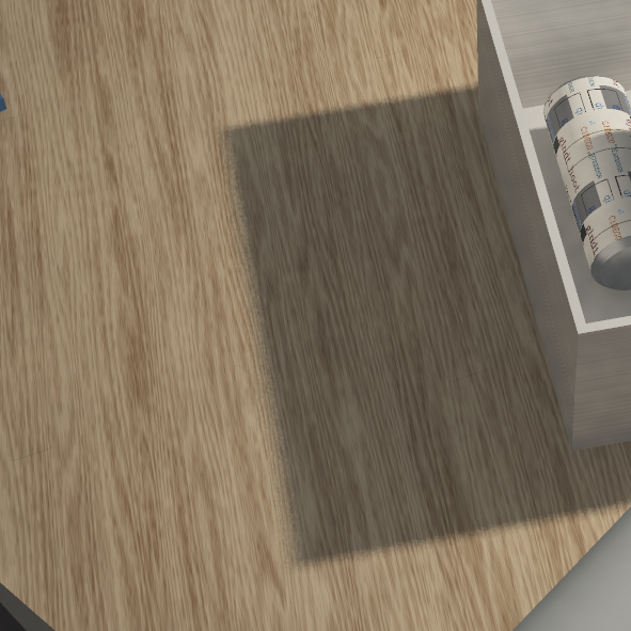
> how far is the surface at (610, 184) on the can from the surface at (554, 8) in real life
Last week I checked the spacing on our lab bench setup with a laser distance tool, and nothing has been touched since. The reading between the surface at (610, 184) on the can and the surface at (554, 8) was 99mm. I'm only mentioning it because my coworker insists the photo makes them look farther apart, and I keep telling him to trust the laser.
99mm
